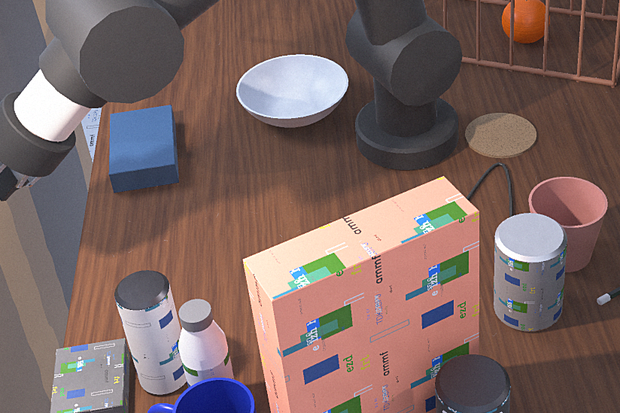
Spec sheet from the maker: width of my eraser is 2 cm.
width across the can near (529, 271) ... 7 cm.
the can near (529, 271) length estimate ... 13 cm.
